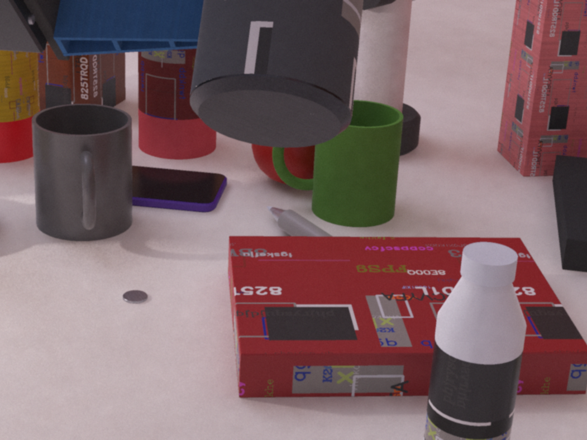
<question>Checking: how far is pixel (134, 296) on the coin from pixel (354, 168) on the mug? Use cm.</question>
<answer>22.7</answer>
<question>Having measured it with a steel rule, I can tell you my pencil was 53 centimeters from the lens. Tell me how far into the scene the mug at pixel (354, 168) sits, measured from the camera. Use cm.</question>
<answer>98.9</answer>
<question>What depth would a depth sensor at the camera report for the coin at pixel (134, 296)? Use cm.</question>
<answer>87.2</answer>
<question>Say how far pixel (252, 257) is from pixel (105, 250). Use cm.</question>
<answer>14</answer>
